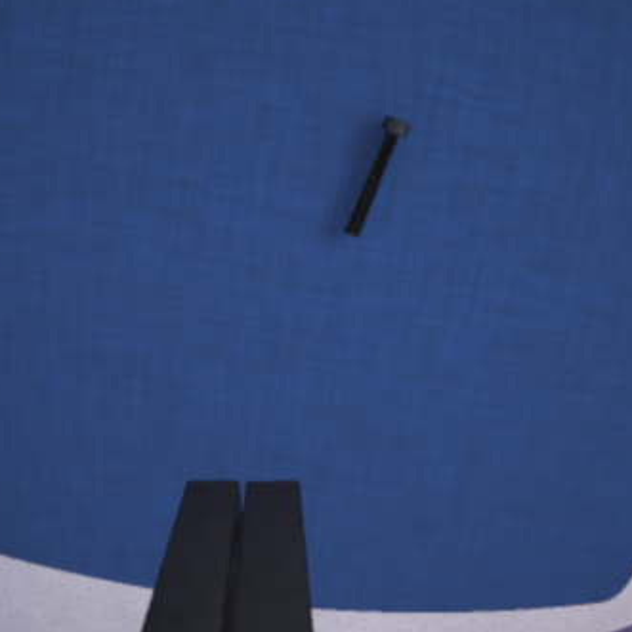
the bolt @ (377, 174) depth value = 17.7 centimeters.
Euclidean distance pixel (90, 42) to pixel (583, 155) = 18.3 centimeters.
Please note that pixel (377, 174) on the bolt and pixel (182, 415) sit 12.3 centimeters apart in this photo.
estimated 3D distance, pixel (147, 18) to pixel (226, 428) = 16.1 centimeters.
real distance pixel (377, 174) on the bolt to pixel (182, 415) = 12.3 centimeters.
